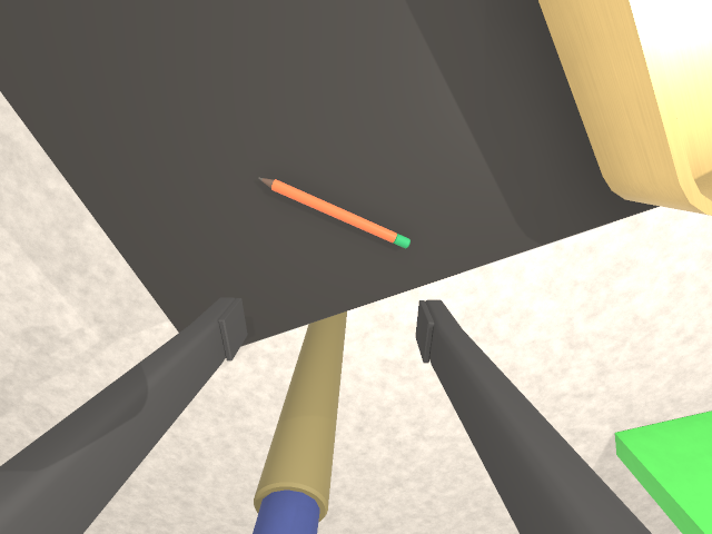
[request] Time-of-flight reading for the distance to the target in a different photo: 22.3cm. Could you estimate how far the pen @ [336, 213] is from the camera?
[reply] Approximately 21.7cm
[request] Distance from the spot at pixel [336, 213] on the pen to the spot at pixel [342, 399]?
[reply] Approximately 128.7cm
